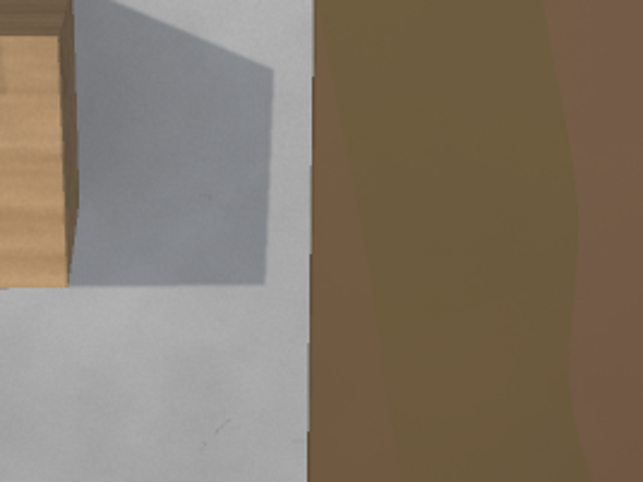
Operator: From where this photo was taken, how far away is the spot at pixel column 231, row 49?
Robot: ~28.3 centimeters
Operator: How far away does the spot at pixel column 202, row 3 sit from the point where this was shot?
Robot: ~27.8 centimeters
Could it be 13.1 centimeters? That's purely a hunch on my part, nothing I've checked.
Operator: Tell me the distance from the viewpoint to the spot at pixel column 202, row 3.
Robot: ~27.8 centimeters
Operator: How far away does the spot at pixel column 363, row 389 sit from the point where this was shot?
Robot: ~32.3 centimeters
